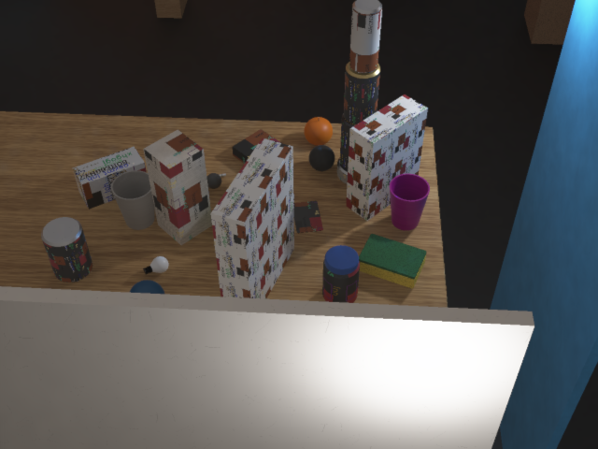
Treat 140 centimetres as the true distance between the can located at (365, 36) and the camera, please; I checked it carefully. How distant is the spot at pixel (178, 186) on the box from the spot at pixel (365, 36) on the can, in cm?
43 centimetres
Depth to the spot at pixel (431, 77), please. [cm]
313 centimetres
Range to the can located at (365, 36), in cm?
140 centimetres
